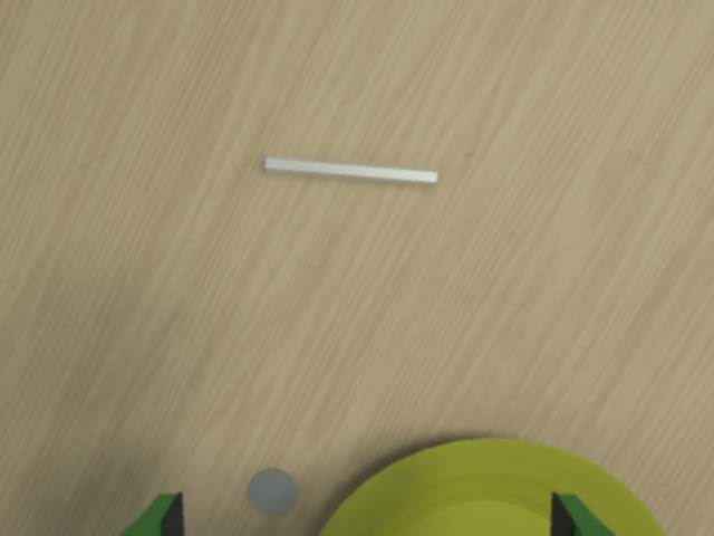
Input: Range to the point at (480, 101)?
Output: It's about 258 mm away.
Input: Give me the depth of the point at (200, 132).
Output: Around 262 mm.
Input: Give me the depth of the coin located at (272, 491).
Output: Roughly 282 mm.
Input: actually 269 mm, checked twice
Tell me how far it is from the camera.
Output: It's 269 mm away.
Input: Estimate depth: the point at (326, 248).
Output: 256 mm.
